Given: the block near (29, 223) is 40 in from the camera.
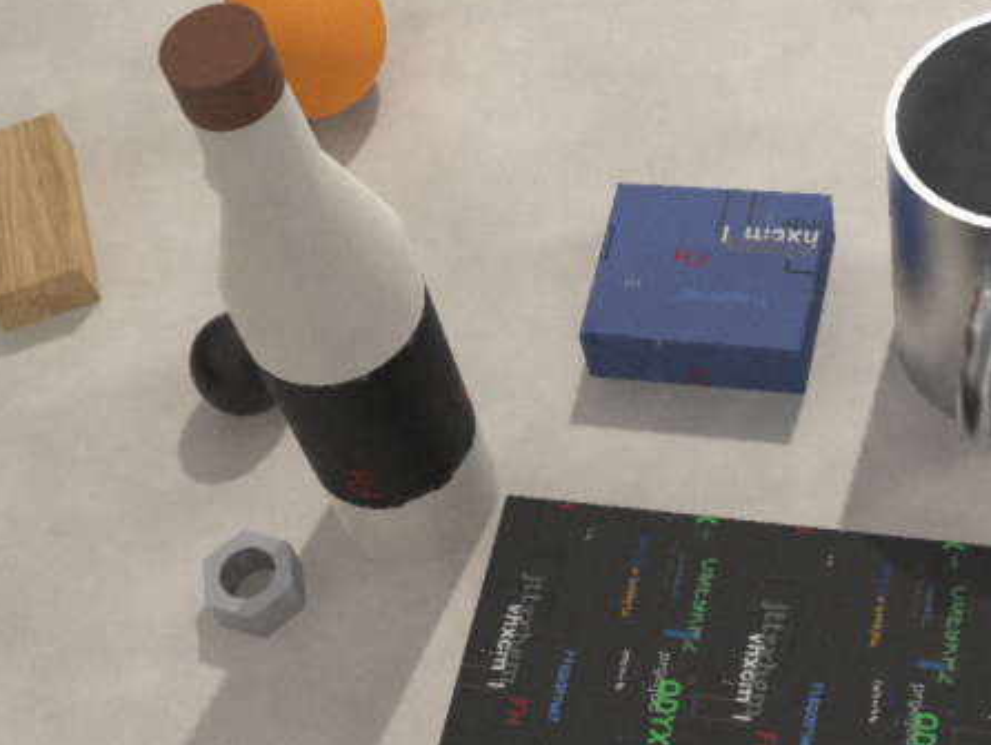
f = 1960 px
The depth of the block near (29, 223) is 40 in.
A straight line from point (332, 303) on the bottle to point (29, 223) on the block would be 13 in long.
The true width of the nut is 2 in.
